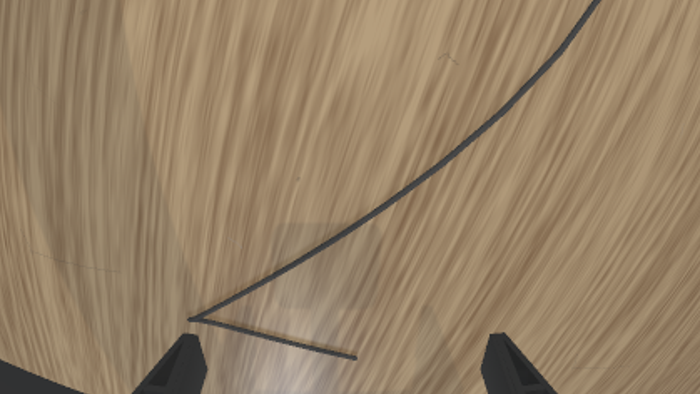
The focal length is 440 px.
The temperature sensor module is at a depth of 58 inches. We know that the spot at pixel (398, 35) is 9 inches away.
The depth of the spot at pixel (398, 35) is 9 inches.
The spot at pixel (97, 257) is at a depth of 12 inches.
